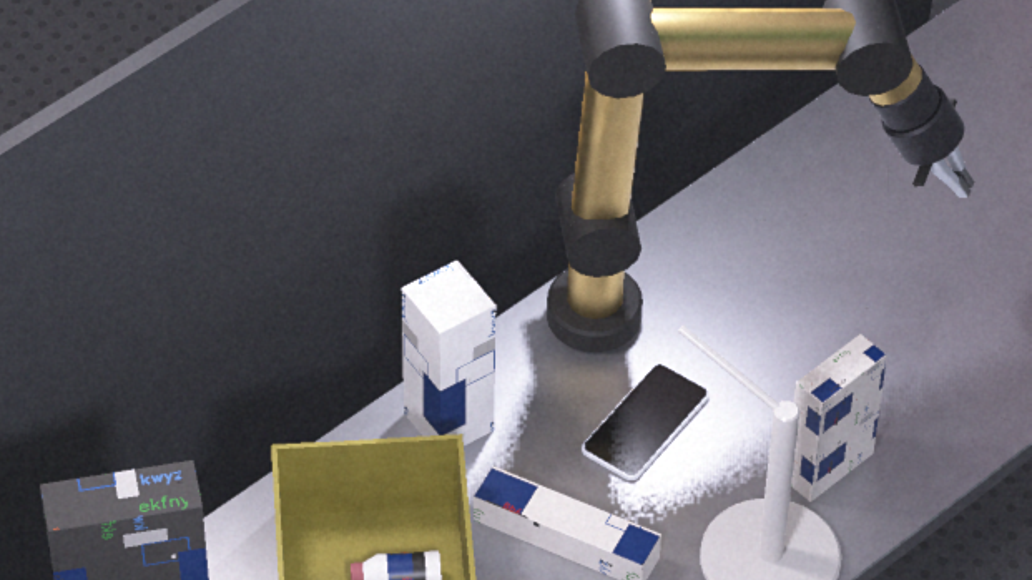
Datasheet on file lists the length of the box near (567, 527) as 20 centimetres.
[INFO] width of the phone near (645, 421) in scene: 7 centimetres
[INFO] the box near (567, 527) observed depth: 383 centimetres
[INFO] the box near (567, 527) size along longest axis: 20 centimetres
